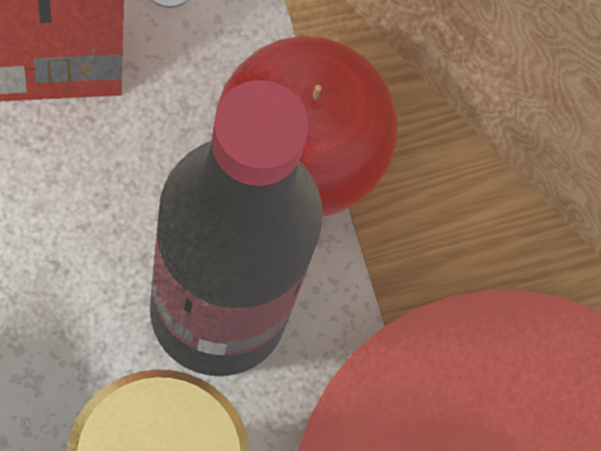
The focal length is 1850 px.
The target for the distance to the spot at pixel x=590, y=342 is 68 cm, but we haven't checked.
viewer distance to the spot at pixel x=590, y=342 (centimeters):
80.2
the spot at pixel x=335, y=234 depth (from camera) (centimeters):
82.5
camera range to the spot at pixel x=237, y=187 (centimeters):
60.9
